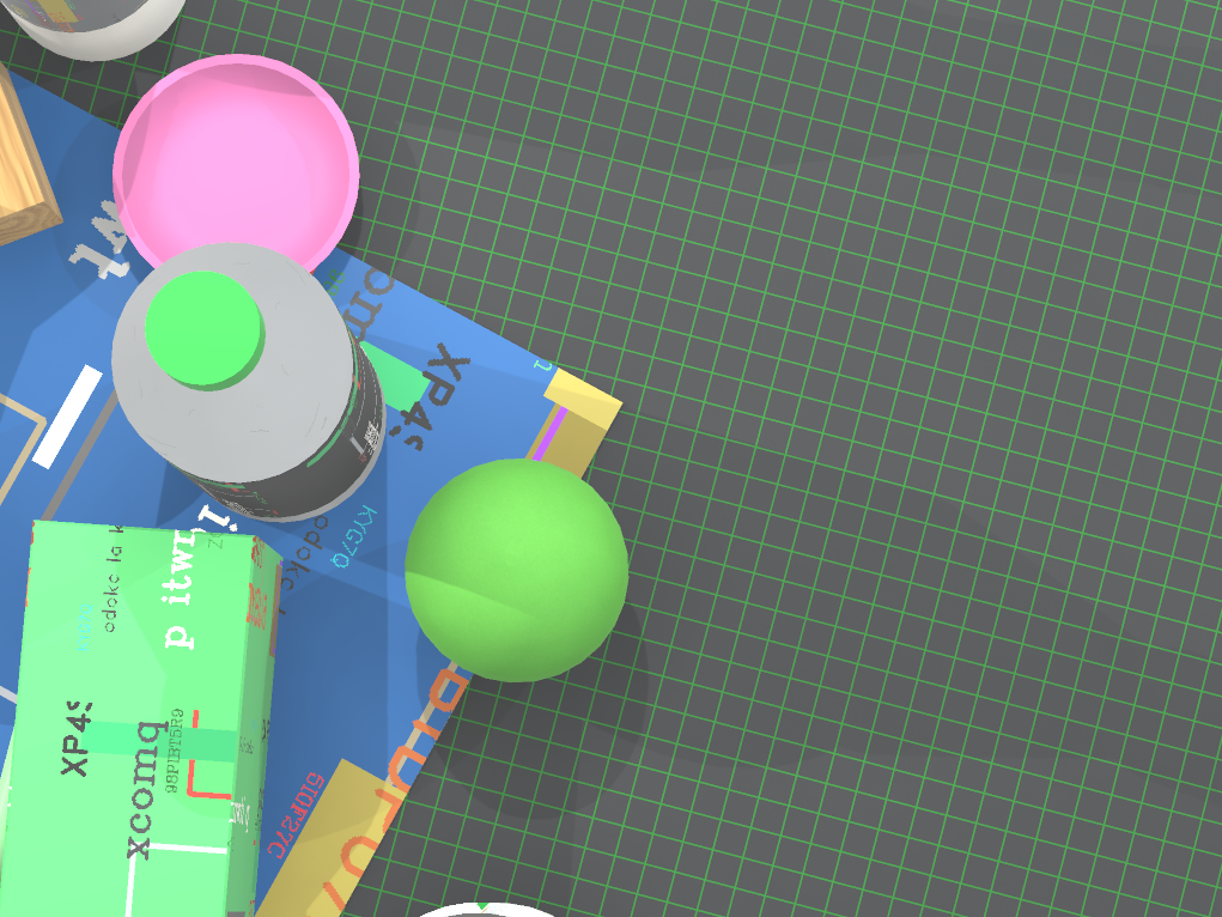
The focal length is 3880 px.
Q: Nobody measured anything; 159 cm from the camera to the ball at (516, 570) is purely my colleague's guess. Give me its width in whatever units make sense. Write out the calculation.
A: Distance ~ 114.4 cm
Opposite edges: (405, 570), (627, 570)
Apparent size = 627 - 405 = 222 px
Real size = distance * apparent size / focal length = 114.4 * 222 / 3880 = 6.5 cm
